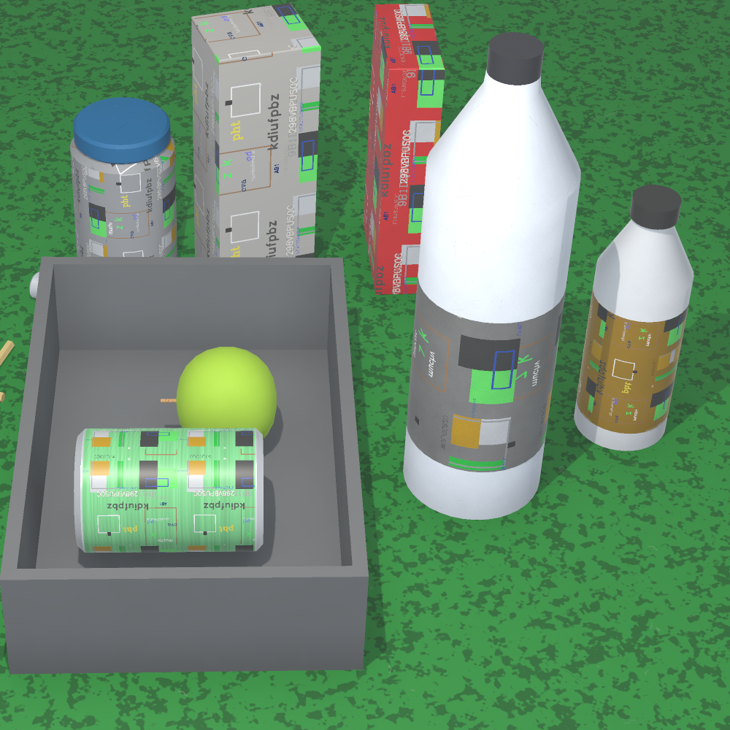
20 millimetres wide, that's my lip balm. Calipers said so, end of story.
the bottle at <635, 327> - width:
60 millimetres
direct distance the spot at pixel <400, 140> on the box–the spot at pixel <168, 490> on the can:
322 millimetres
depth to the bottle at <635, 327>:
1189 millimetres
